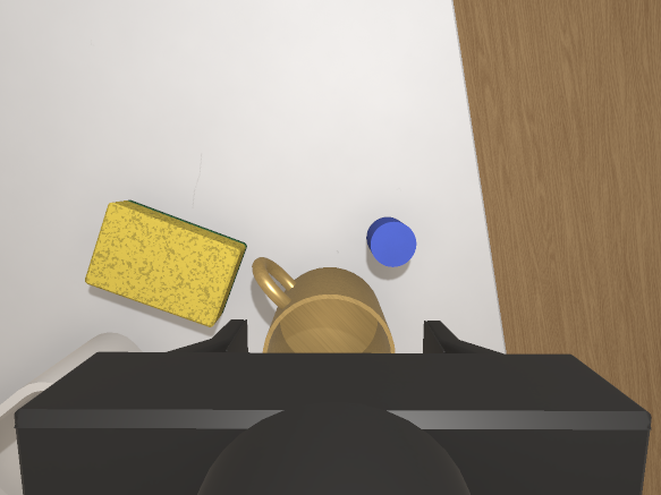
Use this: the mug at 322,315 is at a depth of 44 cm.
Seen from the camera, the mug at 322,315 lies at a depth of 44 cm.
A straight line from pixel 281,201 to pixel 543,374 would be 34 cm long.
